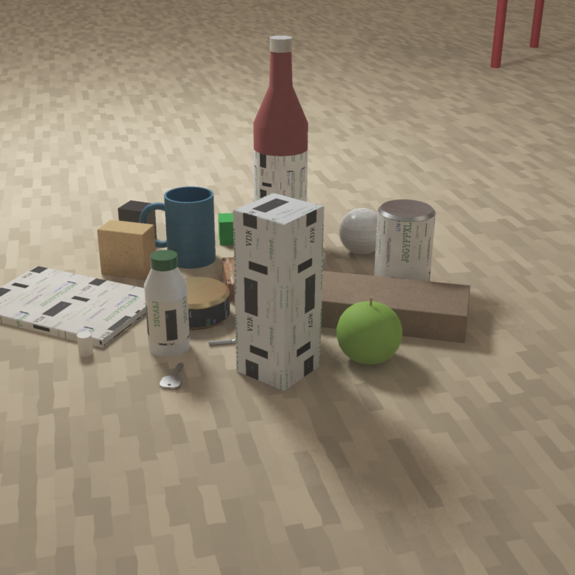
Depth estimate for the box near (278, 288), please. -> 86.9 centimetres
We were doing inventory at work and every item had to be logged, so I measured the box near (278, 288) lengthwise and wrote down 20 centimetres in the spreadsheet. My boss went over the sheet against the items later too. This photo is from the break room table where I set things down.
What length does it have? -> 20 centimetres
